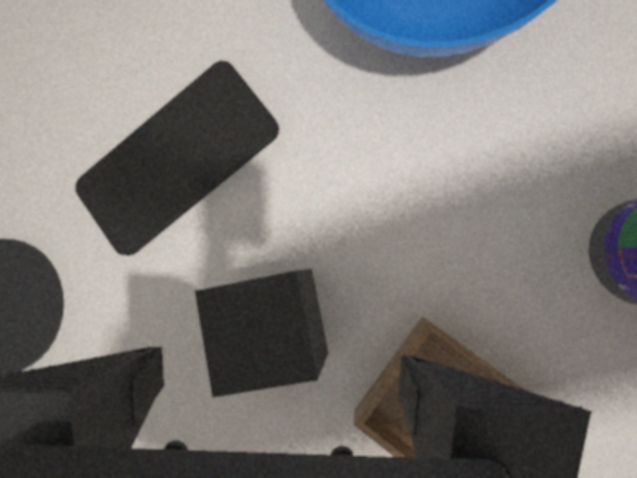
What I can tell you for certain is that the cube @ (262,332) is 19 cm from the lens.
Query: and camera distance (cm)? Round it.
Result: 19
